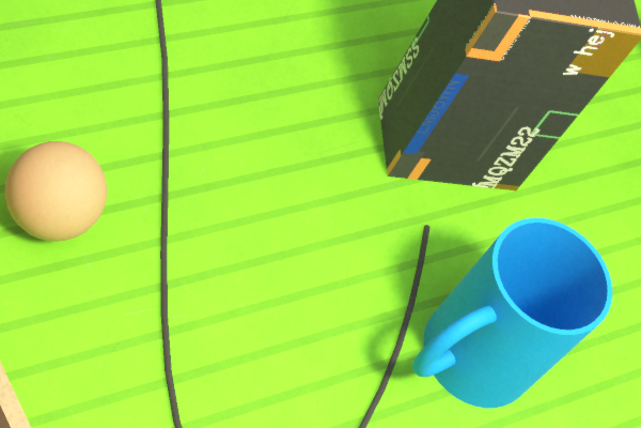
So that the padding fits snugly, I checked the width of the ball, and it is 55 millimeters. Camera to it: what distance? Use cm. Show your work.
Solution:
Actual size = 5.5 cm (as stated)
Edge pixels: (10, 213), (100, 168)
Apparent size = √((100 - 10)² + (213 - 168)²) = 101 px
Focal length ≈ 1300 px
Depth = focal length · actual size / apparent size = 1300 · 5.5 / 101 = 70.8 cm
